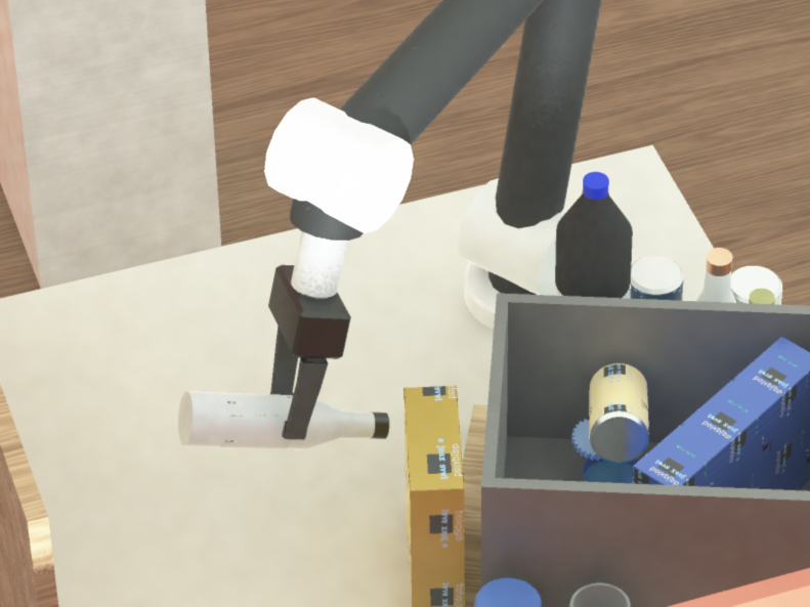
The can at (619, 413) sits 12.8 feet from the camera.
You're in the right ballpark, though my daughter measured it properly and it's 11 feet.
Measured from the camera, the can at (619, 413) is 11 feet away.
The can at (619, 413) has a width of 0.2 feet.
